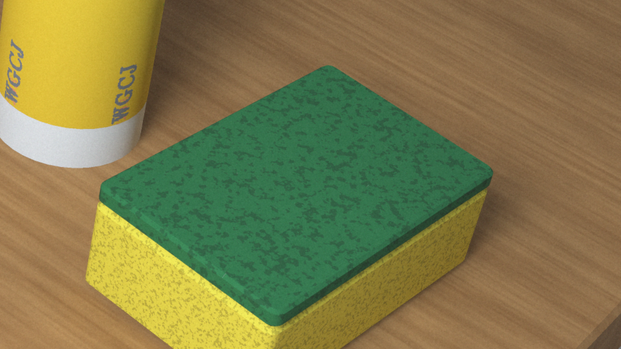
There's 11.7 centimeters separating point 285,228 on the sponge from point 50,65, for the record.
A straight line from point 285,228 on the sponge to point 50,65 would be 11.7 centimeters long.
